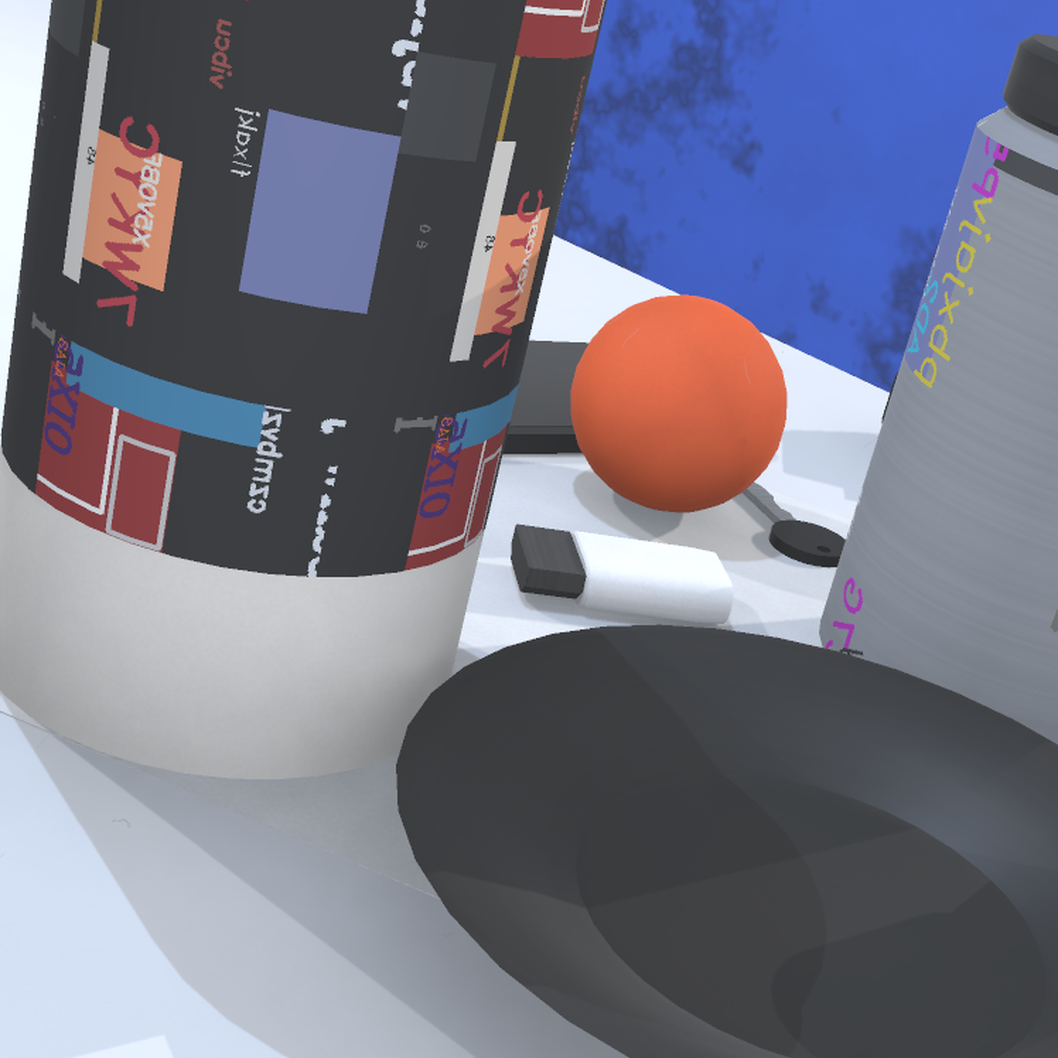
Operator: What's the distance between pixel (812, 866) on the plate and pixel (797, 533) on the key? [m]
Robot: 0.163 m
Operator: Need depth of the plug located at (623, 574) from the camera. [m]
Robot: 0.403 m
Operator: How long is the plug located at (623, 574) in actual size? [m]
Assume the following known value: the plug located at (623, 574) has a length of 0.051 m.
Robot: 0.051 m
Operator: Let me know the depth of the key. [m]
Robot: 0.475 m
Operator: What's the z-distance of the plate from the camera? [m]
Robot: 0.323 m
